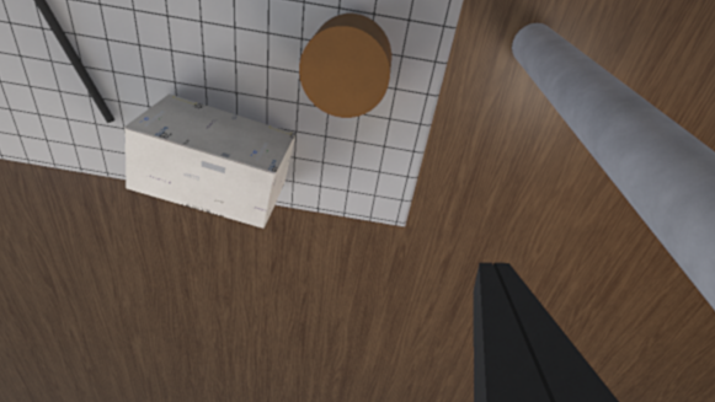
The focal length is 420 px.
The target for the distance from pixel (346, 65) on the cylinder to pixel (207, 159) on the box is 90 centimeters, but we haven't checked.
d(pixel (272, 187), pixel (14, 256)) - 173.4 centimeters
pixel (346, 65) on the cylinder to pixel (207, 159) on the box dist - 9 centimeters
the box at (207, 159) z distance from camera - 23 centimeters
